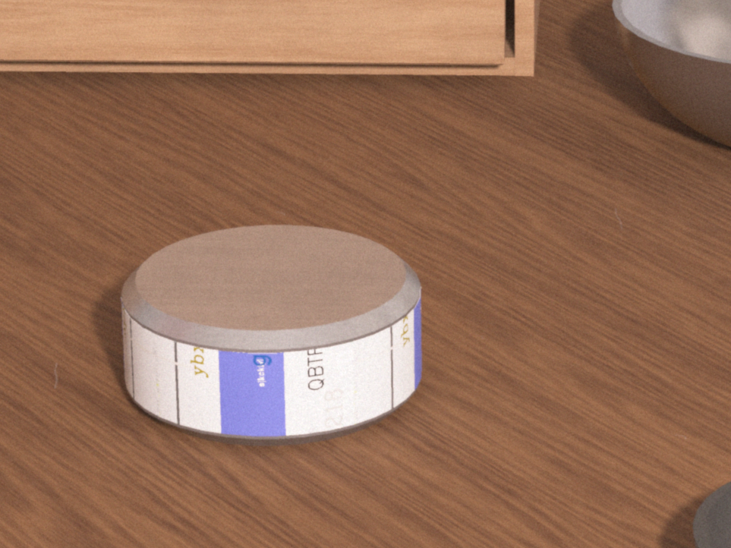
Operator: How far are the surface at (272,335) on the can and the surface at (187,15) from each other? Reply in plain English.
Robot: The straight-line distance between the surface at (272,335) on the can and the surface at (187,15) is 11.8 in.
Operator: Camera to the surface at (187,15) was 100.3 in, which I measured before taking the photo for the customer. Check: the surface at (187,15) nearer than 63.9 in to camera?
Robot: No.
